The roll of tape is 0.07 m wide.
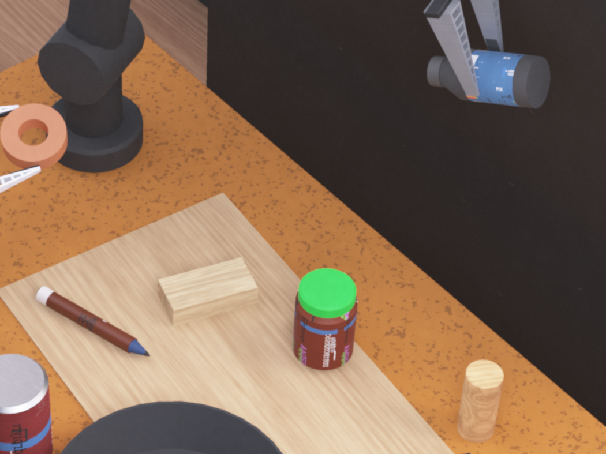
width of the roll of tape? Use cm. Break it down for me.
Physical size = 7.0 cm (as stated)
Answer: 7.0 cm
